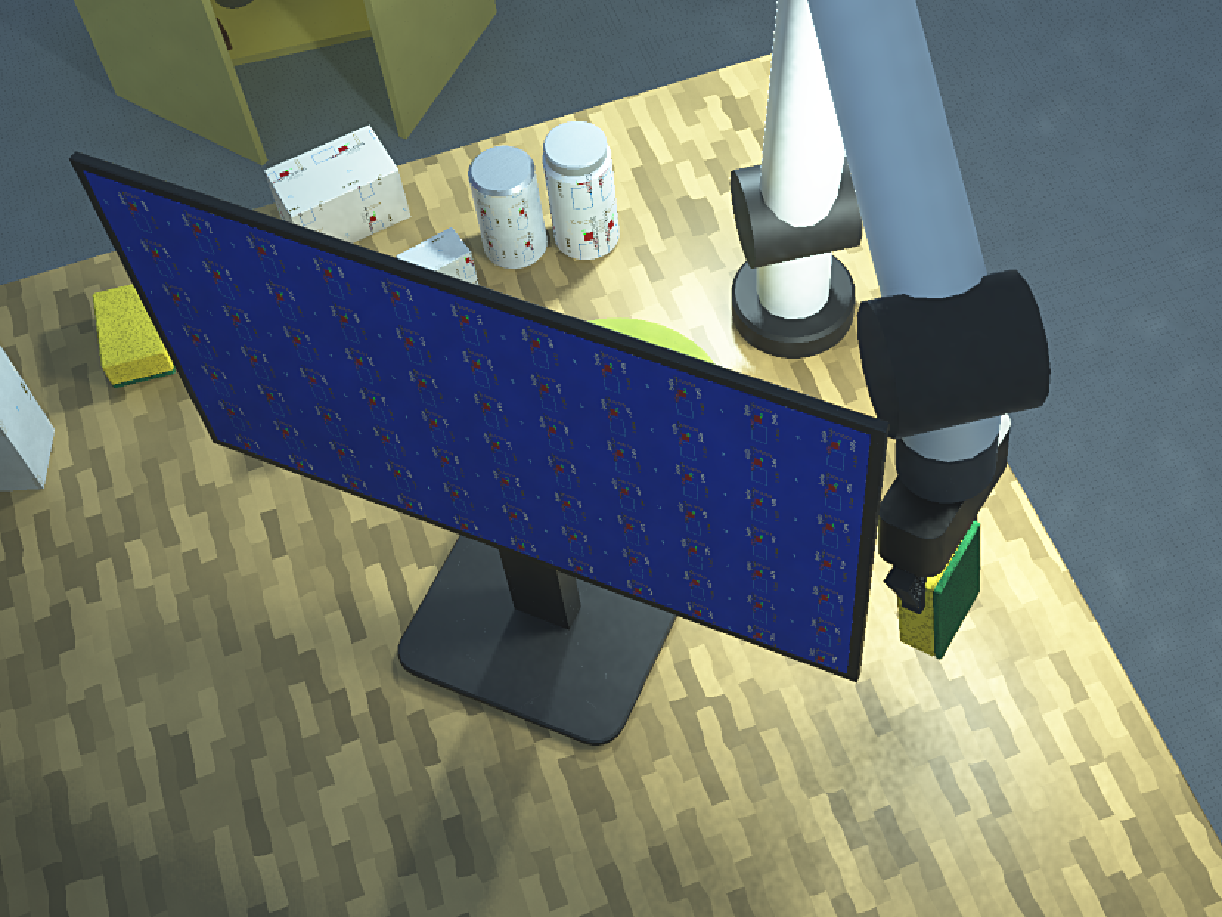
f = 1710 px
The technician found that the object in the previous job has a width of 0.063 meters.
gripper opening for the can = 0.06 meters
